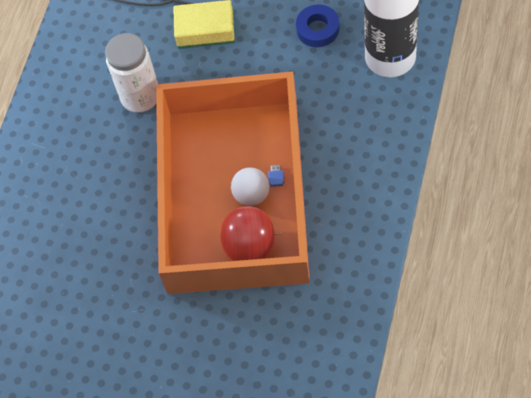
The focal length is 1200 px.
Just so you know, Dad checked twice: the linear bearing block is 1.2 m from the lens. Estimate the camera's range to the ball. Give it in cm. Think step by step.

Physical size ≈ 5.3 cm
Edge pixels: (231, 186), (269, 186)
Size in pixels = 269 - 231 = 38 px
Depth = focal length * physical size / size in pixels = 1200 * 5.3 / 38 = 167.4 cm
